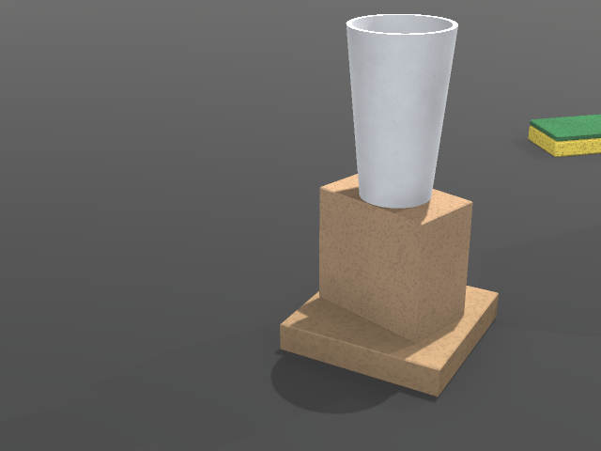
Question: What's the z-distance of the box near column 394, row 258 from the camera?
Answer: 0.536m

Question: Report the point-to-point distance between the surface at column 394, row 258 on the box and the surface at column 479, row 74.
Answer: 0.806m

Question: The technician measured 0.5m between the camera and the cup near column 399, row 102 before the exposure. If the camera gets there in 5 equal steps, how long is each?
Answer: 0.1m

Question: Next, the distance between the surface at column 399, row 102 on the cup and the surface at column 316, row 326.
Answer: 0.16m

